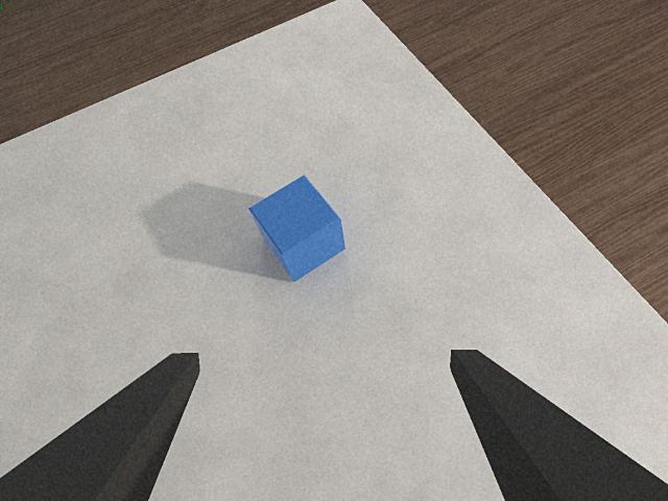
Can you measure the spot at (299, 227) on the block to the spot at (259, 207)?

Straight line: 38 millimetres.

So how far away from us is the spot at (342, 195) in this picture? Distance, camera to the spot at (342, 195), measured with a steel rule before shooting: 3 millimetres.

Roughly 411 millimetres. The 3 millimetres figure must have the wrong number or unit.

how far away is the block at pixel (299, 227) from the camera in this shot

Somewhere near 339 millimetres.

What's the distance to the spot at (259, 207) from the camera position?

Depth: 351 millimetres.

